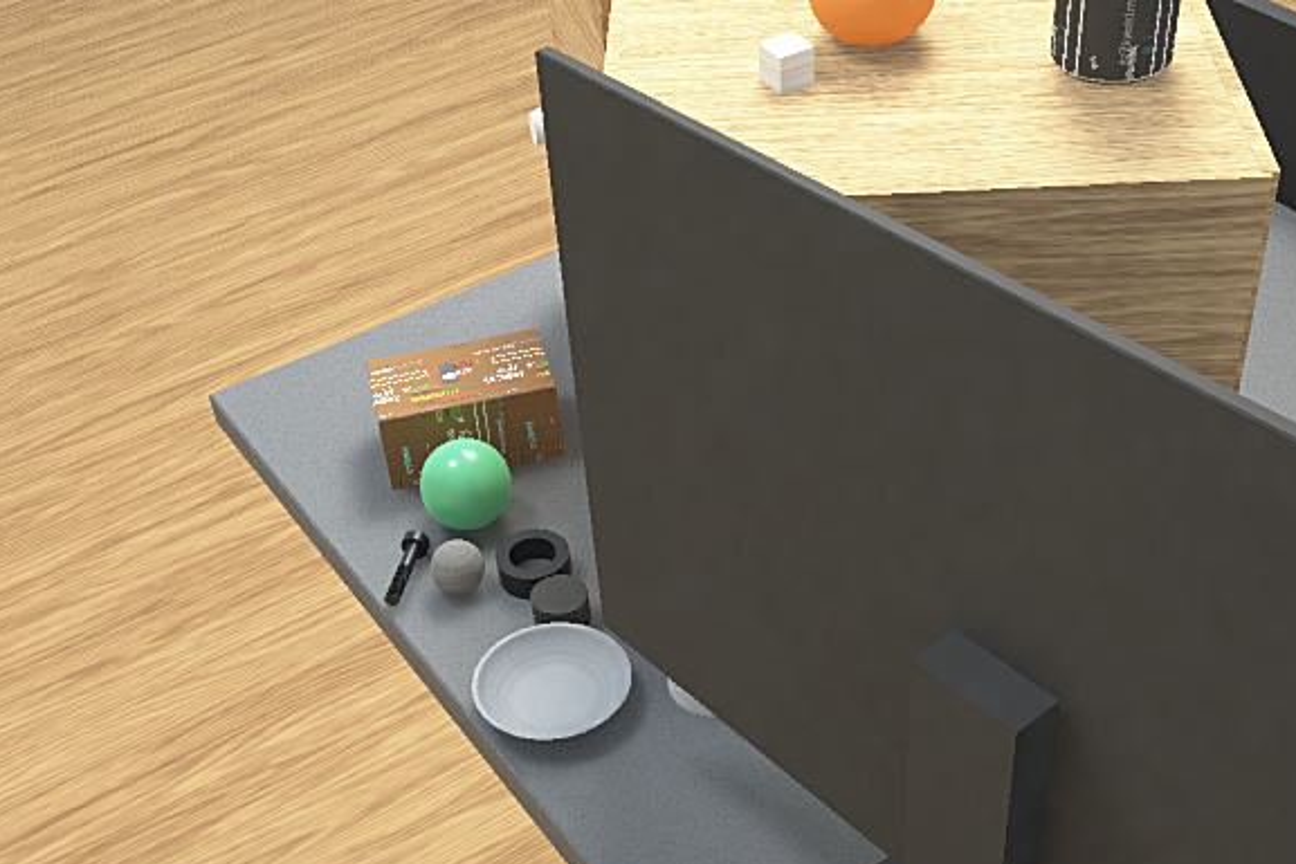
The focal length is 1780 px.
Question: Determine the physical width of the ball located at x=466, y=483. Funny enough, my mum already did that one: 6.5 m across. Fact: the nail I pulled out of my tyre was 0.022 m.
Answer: That 6.5 m doesn't fit this picture. I'd estimate 0.062 m.

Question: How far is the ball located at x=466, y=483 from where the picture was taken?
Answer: 1.188 m.

